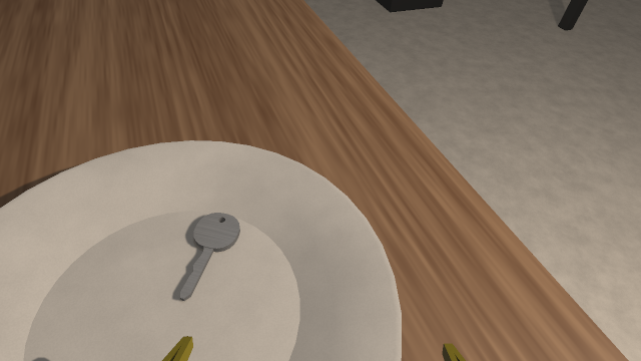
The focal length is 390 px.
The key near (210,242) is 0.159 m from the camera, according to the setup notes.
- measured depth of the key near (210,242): 0.159 m
